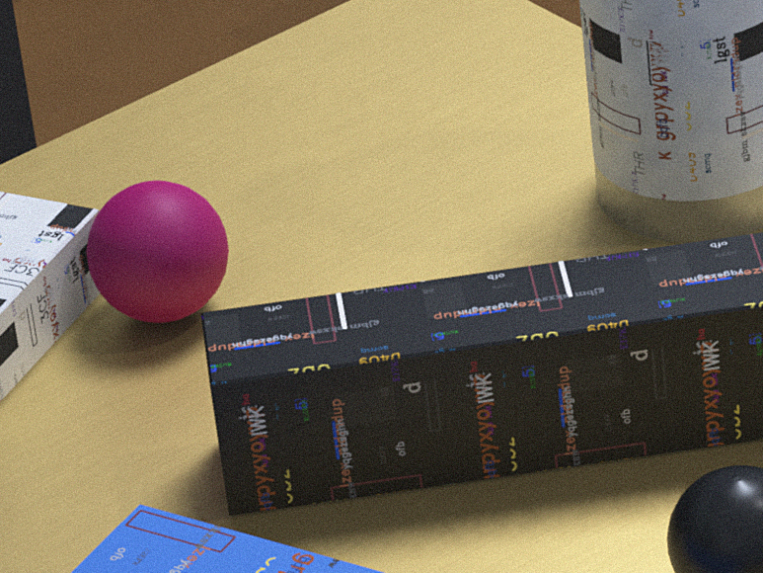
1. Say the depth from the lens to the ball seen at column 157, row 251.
about 1.26 m
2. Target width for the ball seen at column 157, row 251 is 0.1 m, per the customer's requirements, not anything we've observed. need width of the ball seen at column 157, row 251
about 0.04 m
